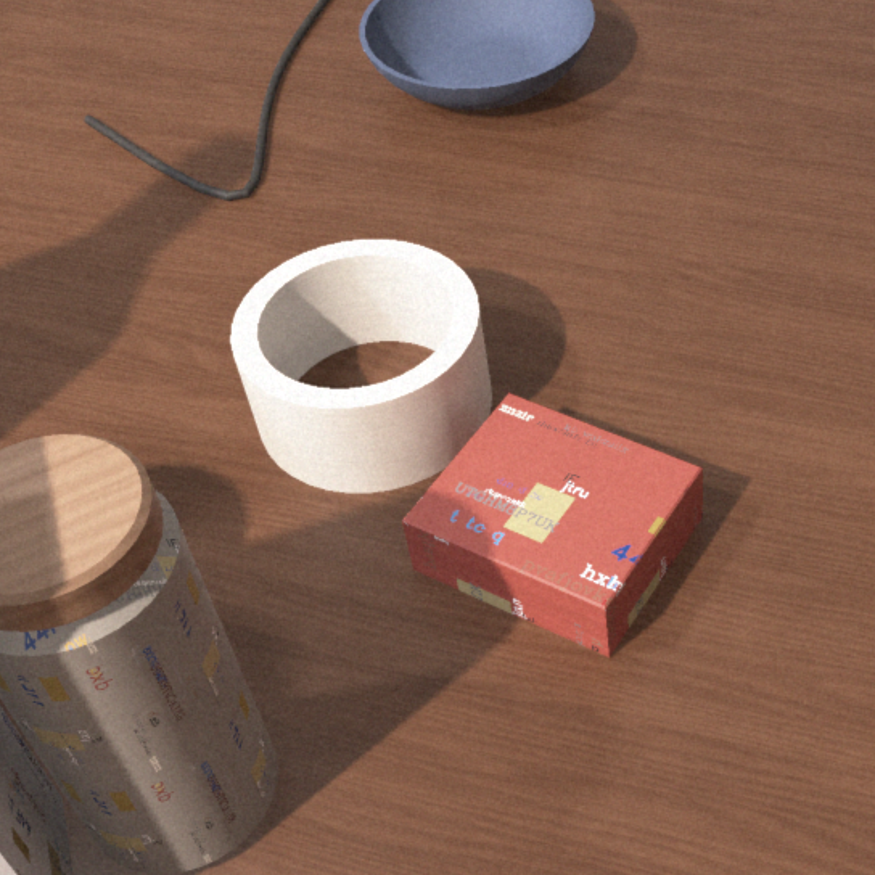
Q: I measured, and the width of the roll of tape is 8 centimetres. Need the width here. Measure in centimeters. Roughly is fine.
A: 8
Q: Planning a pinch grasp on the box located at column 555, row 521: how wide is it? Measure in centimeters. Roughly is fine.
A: 8
